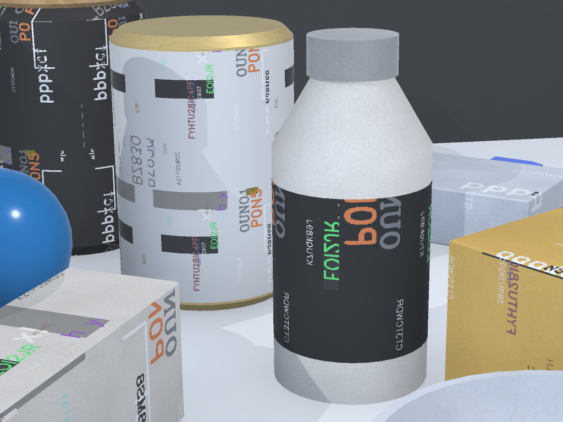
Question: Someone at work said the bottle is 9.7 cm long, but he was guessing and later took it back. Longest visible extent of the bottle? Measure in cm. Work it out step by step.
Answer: Distance ~ 38.1 cm
Edges: (352, 28), (352, 404)
Span in pixels = 404 - 28 = 376 px
Focal length ~ 1160 px
Real span = distance * span in pixels / focal length = 38.1 * 376 / 1160 = 12.3 cm
